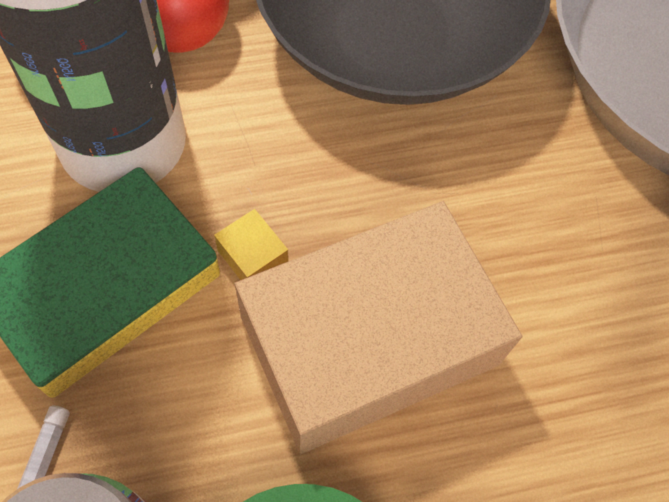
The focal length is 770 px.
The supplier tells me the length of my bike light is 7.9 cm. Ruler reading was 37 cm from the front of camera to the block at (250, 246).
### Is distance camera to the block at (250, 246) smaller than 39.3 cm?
yes

